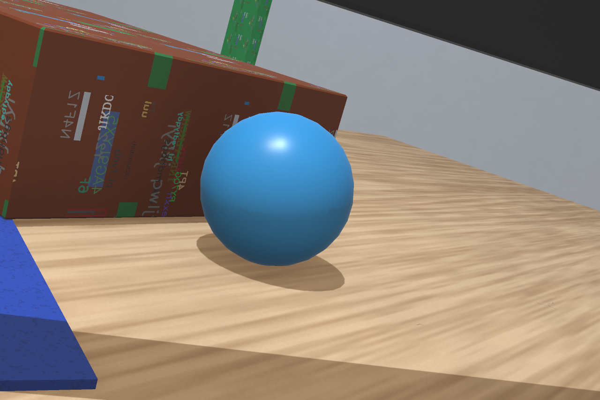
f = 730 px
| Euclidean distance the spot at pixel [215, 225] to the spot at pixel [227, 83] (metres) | 0.063 |
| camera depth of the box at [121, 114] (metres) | 0.253 |
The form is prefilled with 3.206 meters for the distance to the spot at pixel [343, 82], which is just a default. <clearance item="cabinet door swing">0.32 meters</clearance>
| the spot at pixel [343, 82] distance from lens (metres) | 3.2 |
